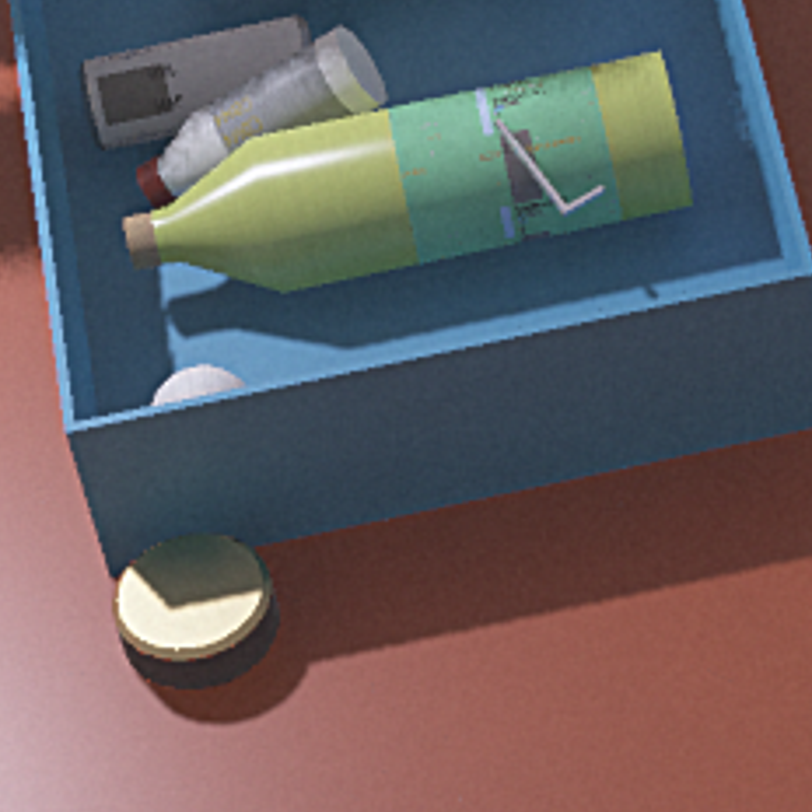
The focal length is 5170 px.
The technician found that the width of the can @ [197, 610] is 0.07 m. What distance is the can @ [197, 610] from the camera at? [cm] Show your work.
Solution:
True size = 7.0 cm (given)
Opposite edges: (120, 637), (272, 586)
Apparent size = sqrt((272 - 120)^2 + (637 - 586)^2) = 160 px
Distance = focal length * true size / apparent size = 5170 * 7.0 / 160 = 226.2 cm
